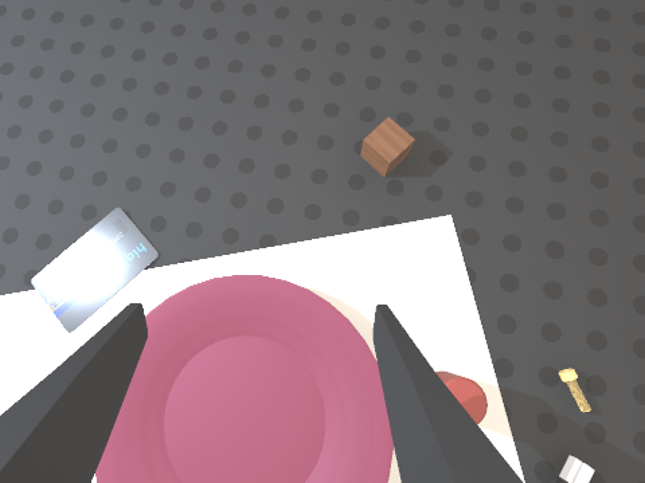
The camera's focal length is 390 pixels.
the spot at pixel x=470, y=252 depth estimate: 0.286 m
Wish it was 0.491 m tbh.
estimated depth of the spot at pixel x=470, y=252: 0.286 m
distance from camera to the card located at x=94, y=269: 0.282 m
